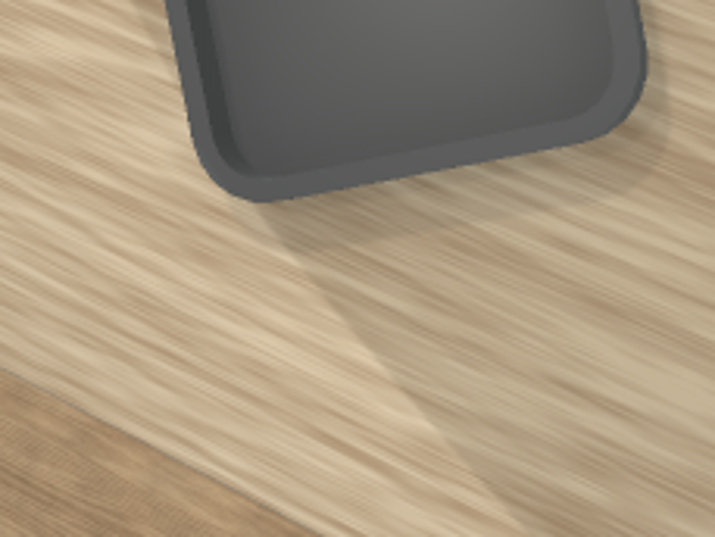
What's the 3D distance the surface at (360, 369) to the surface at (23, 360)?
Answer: About 0.122 meters.
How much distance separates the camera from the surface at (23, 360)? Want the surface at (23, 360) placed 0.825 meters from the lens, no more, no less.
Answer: About 0.405 meters.
